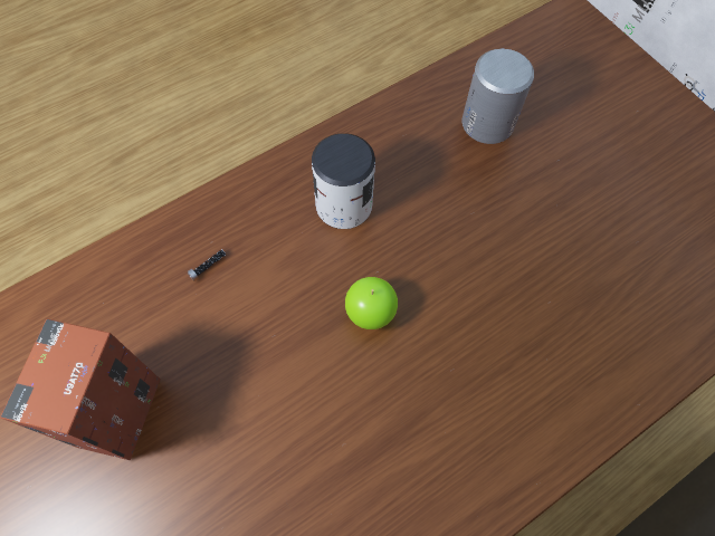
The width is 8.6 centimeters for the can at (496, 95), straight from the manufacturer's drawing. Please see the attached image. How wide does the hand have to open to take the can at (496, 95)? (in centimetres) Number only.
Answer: 8.6
